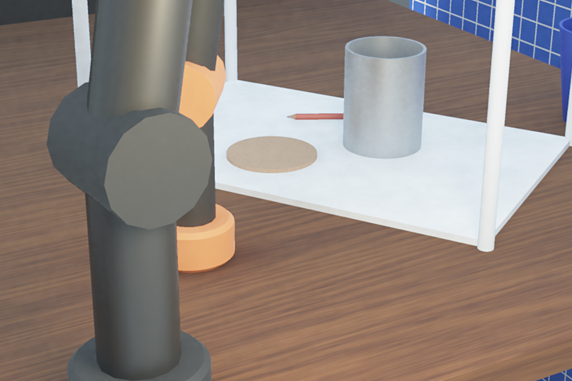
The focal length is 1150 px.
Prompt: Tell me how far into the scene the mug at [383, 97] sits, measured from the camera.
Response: 1105 millimeters.

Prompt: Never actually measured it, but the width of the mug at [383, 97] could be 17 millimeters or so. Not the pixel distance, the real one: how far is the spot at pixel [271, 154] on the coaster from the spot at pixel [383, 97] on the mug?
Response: 124 millimeters.

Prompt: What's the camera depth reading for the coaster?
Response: 1127 millimeters.

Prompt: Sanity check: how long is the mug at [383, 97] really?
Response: 129 millimeters.

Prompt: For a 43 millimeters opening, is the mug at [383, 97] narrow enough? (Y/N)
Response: N.

